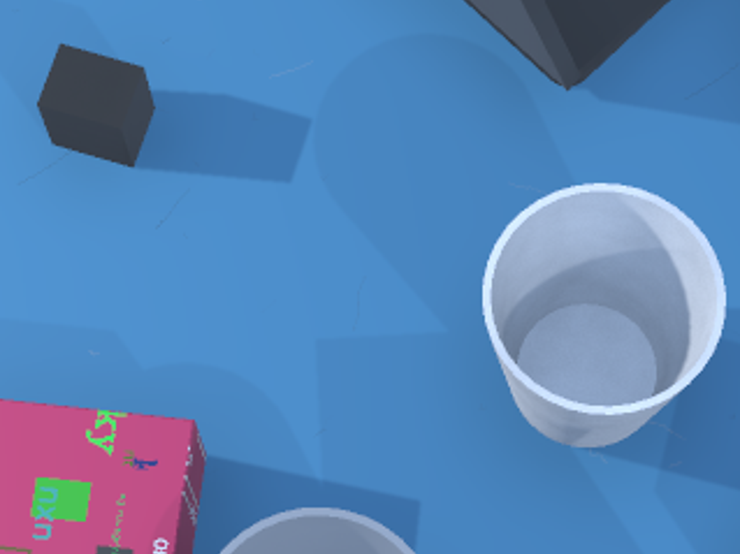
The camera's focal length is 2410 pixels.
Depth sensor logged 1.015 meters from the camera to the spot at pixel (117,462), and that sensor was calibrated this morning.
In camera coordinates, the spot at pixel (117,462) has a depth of 1.015 meters.
